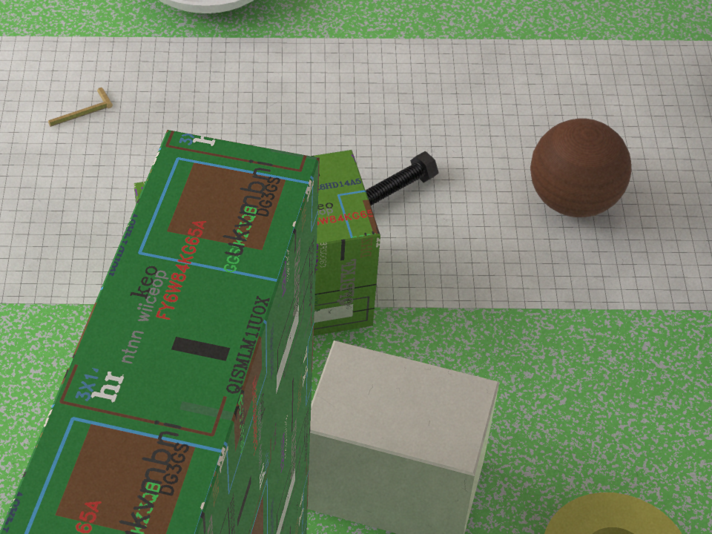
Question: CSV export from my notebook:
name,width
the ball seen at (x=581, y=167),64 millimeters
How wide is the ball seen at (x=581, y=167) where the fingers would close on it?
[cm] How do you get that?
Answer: True size ≈ 6.4 cm, as given
There's nothing to calculate: the width is 6.4 cm.
